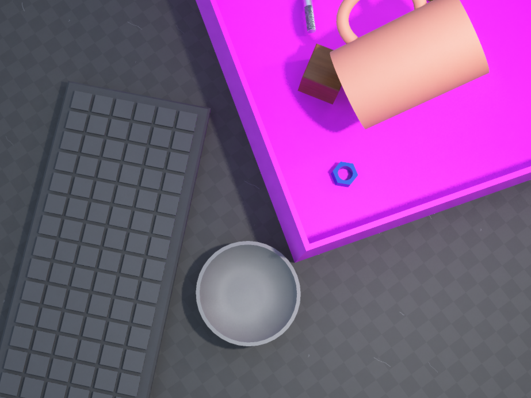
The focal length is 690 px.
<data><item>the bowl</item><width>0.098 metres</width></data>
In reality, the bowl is 0.098 metres wide.
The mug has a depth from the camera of 0.59 metres.
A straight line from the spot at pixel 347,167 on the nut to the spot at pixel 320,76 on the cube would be 0.095 metres long.
